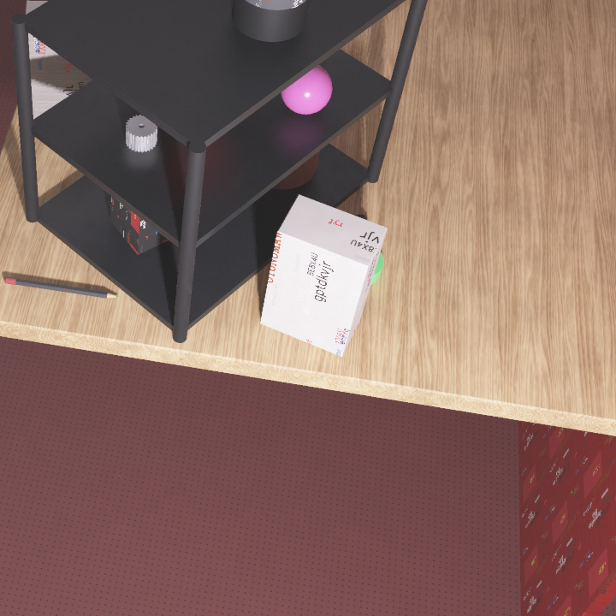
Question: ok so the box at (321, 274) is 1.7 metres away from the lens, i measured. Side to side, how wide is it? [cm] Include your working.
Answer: Distance = 170.0 cm, as given
Opposite edges: (273, 257), (367, 293)
Size in pixels = sqrt((367 - 273)^2 + (293 - 257)^2) = 101 px
Focal length: about 1200 px
Real size = distance * size in pixels / focal length = 170.0 * 101 / 1200 = 14.3 cm
